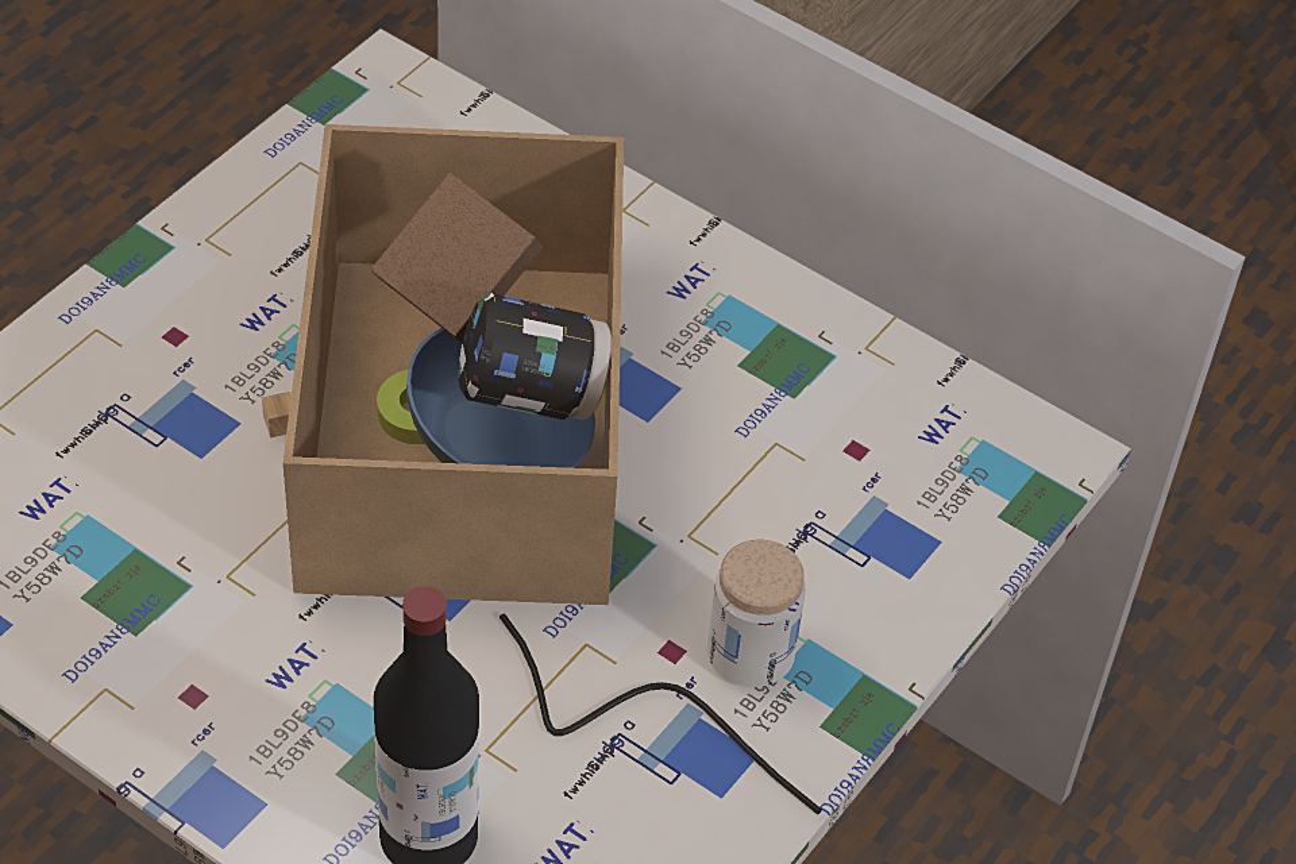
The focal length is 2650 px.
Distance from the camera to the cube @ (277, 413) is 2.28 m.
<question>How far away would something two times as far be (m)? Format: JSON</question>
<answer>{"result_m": 4.56}</answer>
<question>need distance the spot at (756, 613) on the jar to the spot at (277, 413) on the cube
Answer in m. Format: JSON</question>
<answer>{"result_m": 0.48}</answer>
